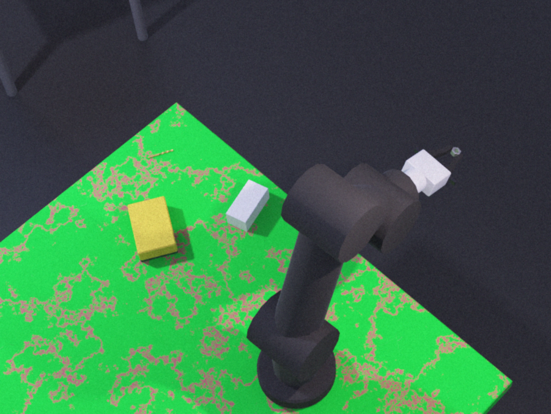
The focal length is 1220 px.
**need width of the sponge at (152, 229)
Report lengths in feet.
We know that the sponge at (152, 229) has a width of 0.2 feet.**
0.2 feet

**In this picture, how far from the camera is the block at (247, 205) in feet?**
6.5 feet

